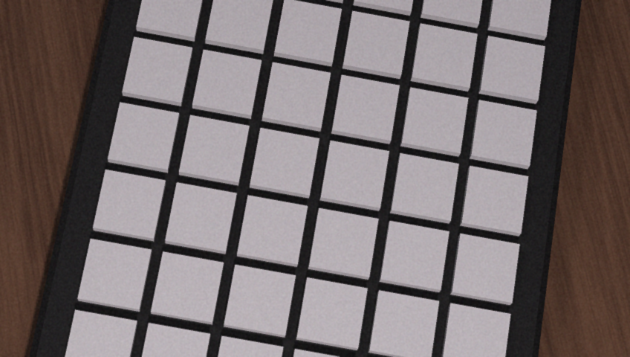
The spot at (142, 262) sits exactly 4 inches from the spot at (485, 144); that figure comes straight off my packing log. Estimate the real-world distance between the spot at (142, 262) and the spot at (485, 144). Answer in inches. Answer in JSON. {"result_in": 4}
